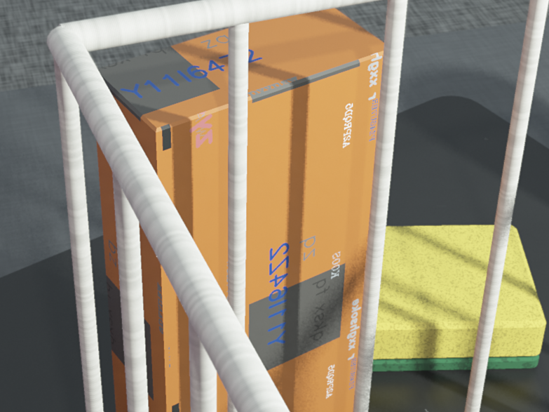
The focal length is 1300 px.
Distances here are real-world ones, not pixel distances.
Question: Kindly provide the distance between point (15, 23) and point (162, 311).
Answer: 1874 mm

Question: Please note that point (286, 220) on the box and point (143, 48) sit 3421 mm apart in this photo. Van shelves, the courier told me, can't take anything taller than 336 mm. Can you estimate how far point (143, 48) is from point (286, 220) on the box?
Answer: 3421 mm

